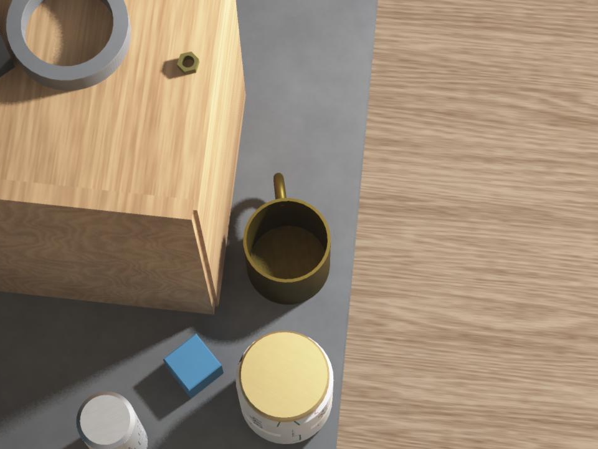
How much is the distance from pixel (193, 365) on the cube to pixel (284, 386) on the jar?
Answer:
The segment joining pixel (193, 365) on the cube and pixel (284, 386) on the jar has a length of 0.13 meters.
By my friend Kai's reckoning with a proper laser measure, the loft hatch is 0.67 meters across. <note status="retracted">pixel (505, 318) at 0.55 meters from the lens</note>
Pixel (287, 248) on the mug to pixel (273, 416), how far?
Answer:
Taking depth into account, pixel (287, 248) on the mug and pixel (273, 416) are 0.22 meters apart.
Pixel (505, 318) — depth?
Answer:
The distance from the camera to pixel (505, 318) is 2.54 meters.
